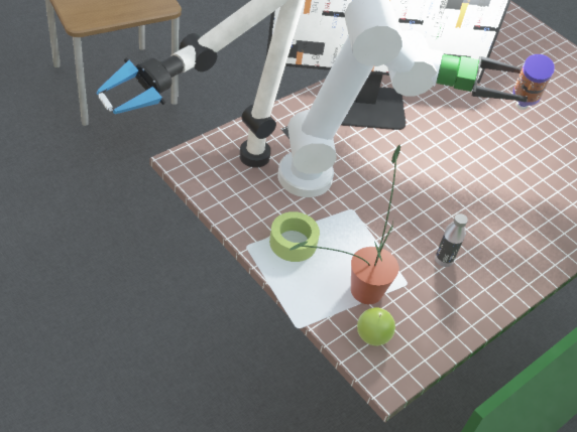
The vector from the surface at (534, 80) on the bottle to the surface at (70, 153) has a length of 1.92 metres.
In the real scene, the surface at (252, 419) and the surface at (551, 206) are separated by 1.11 metres, point to point.
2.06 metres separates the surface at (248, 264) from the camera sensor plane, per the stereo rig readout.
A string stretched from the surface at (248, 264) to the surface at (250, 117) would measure 0.4 metres.
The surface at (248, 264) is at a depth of 2.06 metres.
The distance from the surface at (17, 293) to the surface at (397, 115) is 1.51 metres.
